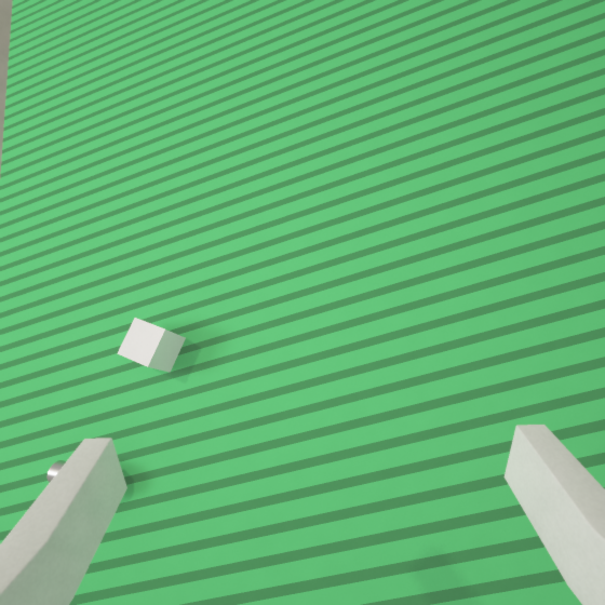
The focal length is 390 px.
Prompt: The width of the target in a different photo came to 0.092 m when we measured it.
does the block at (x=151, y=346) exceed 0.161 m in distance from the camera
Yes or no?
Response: yes

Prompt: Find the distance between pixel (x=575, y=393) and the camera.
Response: 0.215 m

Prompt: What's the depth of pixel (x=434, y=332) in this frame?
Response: 0.243 m

